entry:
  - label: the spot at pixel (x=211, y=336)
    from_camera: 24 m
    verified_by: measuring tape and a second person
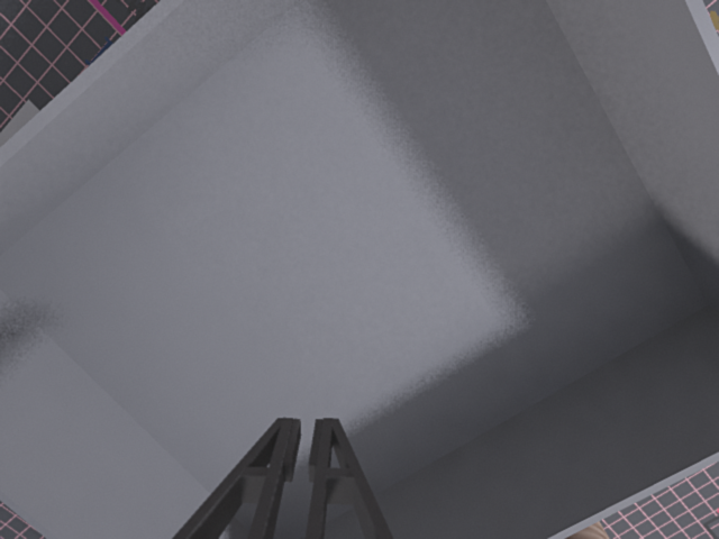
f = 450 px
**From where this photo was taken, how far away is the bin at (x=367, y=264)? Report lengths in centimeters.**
Its depth is about 23cm.

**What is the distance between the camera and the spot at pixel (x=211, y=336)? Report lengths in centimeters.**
Roughly 24cm. The 24 m figure must have the wrong number or unit.

